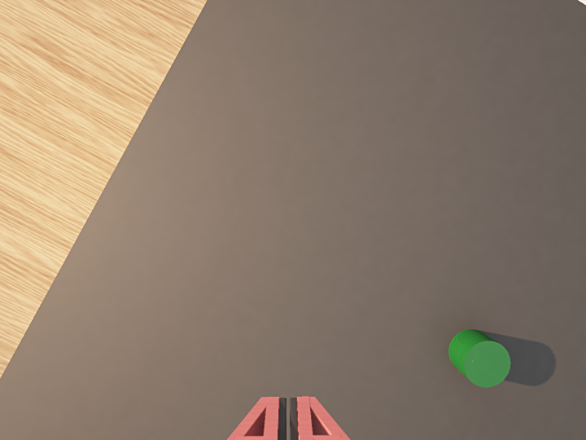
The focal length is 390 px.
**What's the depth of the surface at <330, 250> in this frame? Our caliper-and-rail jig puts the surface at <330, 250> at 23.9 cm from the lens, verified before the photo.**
23.9 cm

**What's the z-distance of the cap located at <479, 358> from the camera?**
22.5 cm

